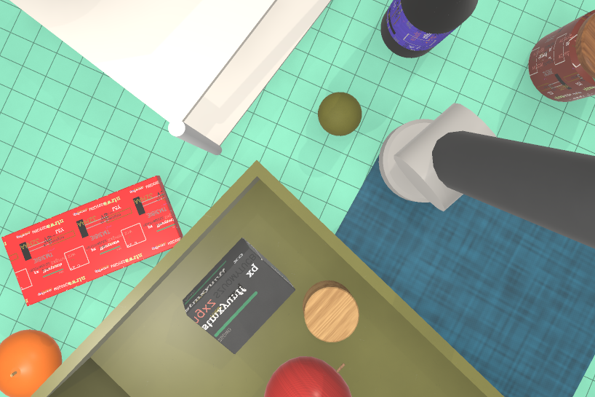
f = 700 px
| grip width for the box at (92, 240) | 0.07 m |
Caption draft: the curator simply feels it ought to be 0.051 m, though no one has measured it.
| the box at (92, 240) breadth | 0.07 m |
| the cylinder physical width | 0.049 m |
